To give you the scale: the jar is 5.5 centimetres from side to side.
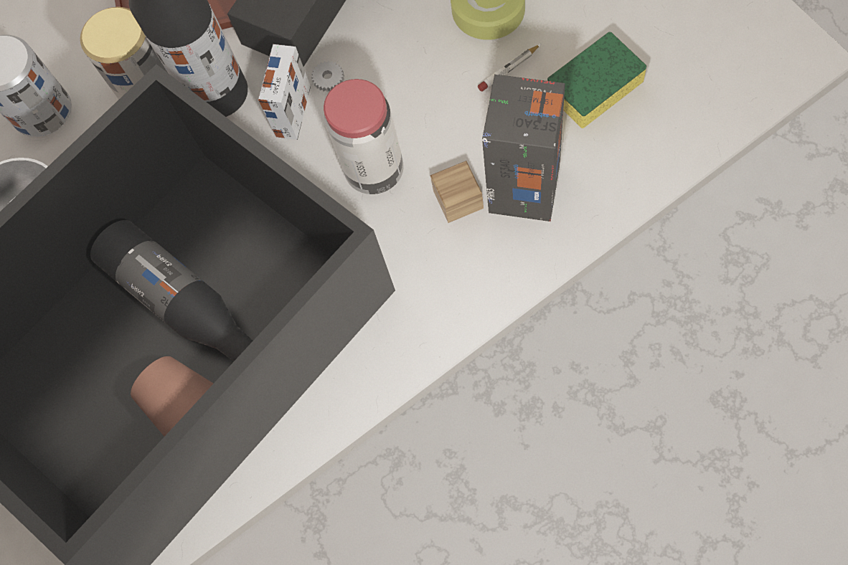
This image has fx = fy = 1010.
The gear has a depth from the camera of 100.2 centimetres.
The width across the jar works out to 5.5 centimetres.
